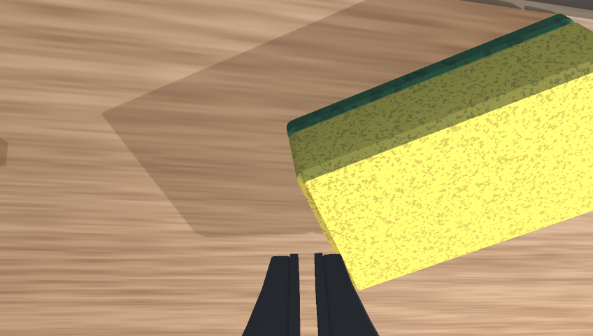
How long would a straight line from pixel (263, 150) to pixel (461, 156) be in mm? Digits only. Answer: 59
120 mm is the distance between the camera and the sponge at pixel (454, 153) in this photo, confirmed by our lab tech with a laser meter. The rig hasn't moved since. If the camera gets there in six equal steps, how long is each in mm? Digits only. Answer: 20
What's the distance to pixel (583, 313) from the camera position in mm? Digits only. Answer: 236
